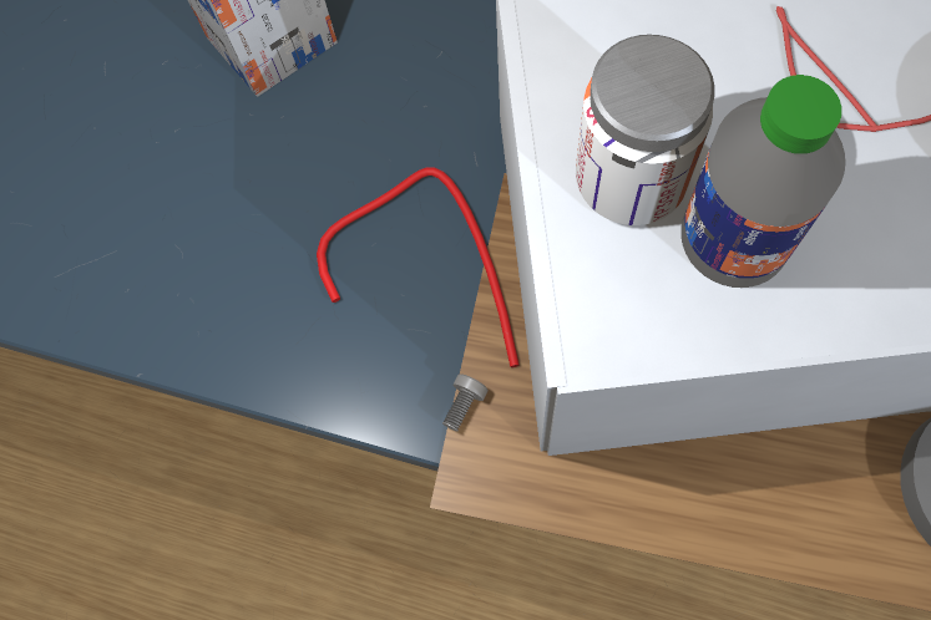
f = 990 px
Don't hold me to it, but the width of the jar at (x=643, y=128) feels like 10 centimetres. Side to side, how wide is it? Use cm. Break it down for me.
Depth: about 46.1 cm
Edges: (581, 122), (706, 137)
Span in the image = sqrt((706 - 581)^2 + (137 - 122)^2) = 126 px
True span = depth * span in the image / focal length = 46.1 * 126 / 990 = 5.9 cm
